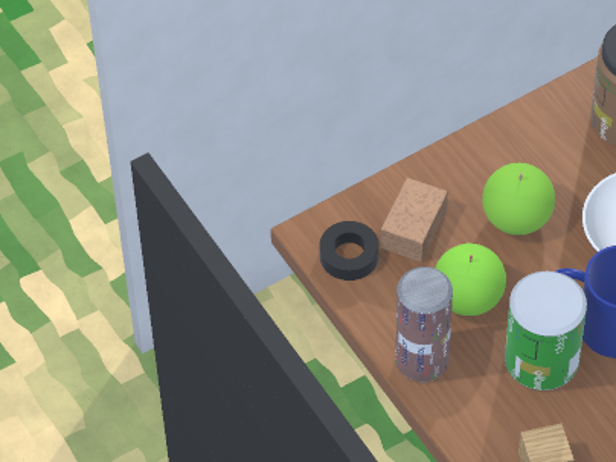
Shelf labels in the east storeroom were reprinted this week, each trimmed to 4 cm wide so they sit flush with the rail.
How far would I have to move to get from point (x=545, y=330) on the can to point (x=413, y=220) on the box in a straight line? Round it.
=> 23 cm
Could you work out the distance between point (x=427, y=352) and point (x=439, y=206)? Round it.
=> 19 cm
